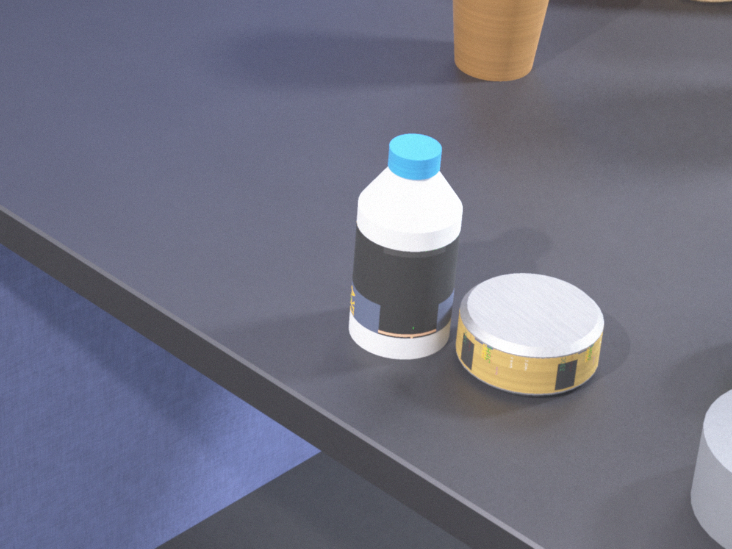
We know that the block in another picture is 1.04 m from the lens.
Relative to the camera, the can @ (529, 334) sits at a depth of 1.33 m.
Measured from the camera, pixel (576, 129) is 1.61 m away.
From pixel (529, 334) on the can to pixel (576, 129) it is 0.31 m.
